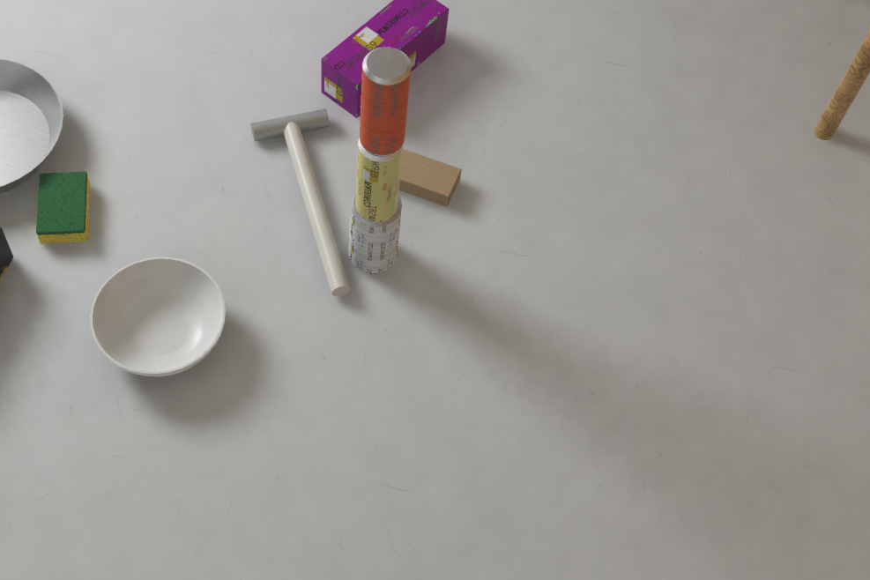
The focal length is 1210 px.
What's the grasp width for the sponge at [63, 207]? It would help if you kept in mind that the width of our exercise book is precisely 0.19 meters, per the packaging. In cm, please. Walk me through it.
Distance ≈ 164.9 cm
Opposite edges: (38, 207), (88, 207)
Span in the image = 88 − 38 = 50 px
Actual span = distance × span in the image / focal length = 164.9 × 50 / 1210 = 6.8 cm
